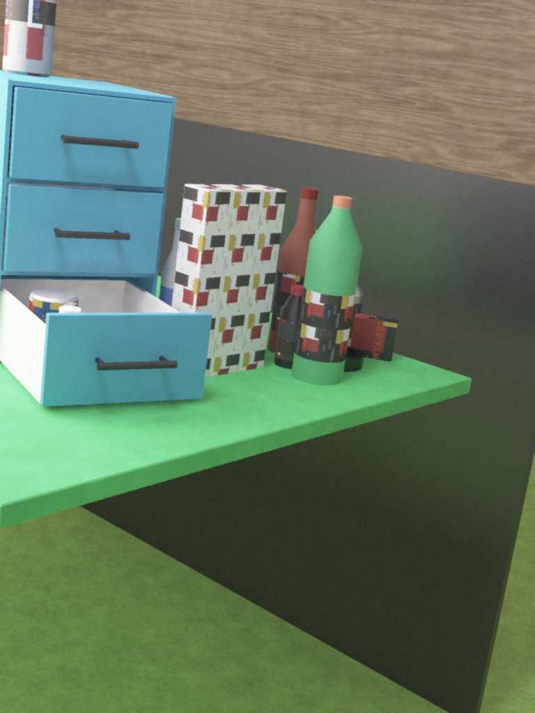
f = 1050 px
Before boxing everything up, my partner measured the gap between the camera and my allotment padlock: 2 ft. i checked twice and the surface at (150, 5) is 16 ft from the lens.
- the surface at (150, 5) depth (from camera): 16 ft.
